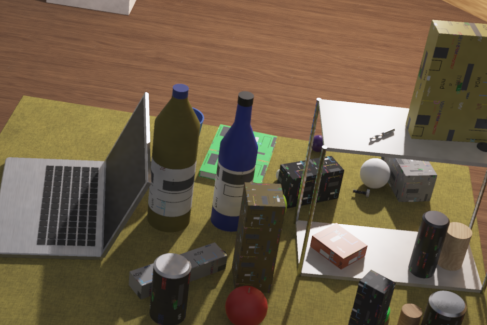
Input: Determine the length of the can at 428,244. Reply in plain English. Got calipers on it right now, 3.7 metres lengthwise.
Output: About 0.14 metres, going by the photo. Is 3.7 metres a typo?
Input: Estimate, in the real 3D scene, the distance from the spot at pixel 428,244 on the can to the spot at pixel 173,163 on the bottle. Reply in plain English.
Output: Roughly 0.51 metres in a straight line.
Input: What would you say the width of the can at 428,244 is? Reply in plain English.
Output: That'd be about 0.05 metres.
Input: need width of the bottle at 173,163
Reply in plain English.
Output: Roughly 0.09 metres.
